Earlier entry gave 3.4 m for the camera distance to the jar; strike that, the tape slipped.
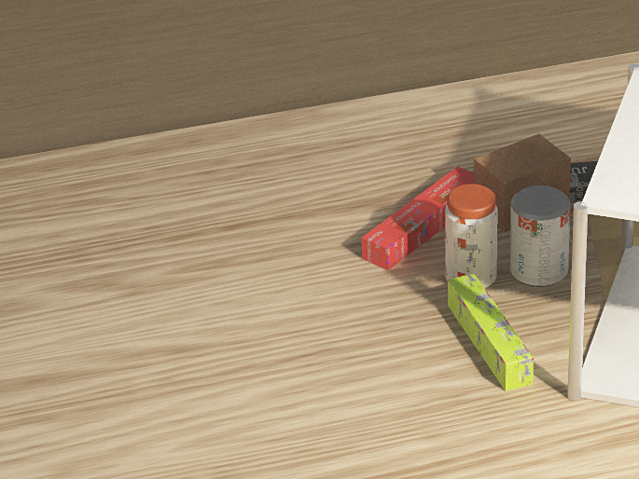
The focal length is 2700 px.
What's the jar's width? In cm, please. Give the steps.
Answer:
Depth ≈ 334.8 cm
Opposite edges: (446, 236), (496, 236)
Size in the image = 496 − 446 = 50 px
Physical size = depth × size in the image / focal length = 334.8 × 50 / 2700 = 6.2 cm
